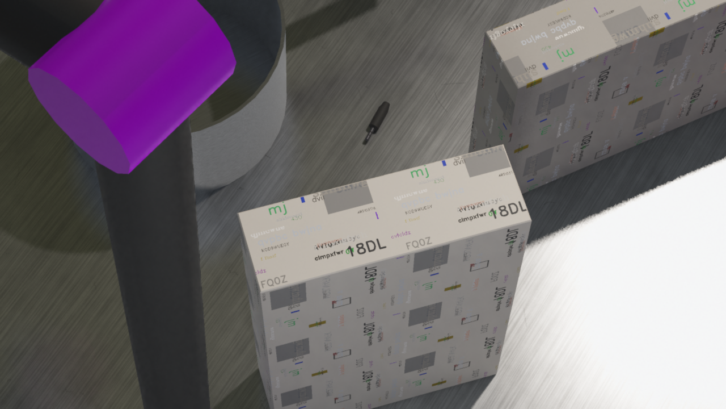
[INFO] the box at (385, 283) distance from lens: 1123 millimetres
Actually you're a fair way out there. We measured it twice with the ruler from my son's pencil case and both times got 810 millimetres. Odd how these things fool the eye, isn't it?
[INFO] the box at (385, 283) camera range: 810 millimetres
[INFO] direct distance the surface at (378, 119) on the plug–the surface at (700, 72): 199 millimetres
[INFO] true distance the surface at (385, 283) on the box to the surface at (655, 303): 254 millimetres
